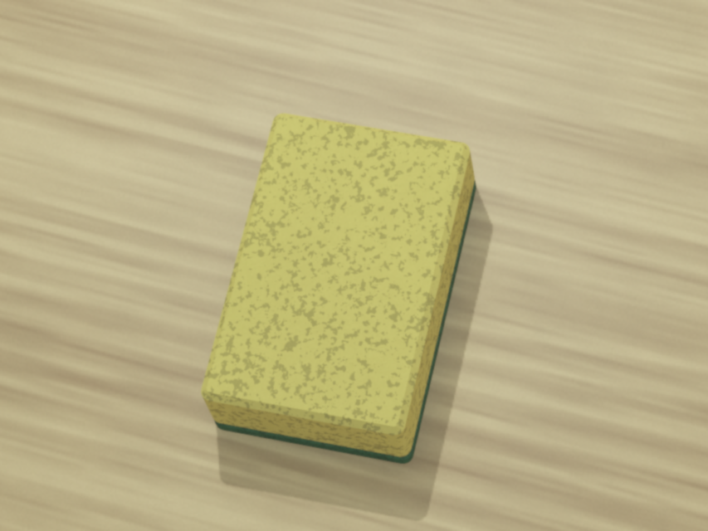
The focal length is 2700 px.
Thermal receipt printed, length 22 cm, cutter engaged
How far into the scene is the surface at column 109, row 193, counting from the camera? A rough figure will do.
About 88 cm.
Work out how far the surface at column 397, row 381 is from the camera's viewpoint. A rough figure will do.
About 81 cm.
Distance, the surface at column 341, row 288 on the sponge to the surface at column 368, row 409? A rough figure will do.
About 4 cm.
